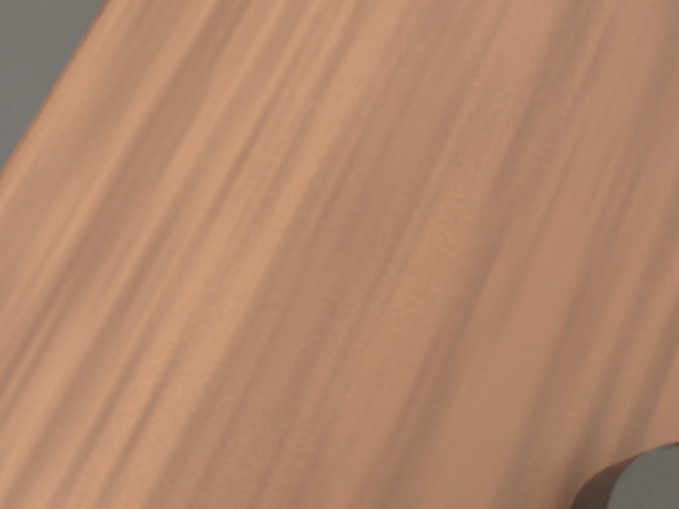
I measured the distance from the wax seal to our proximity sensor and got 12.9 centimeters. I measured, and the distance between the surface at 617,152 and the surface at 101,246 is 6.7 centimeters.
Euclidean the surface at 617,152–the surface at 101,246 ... 6.7 centimeters
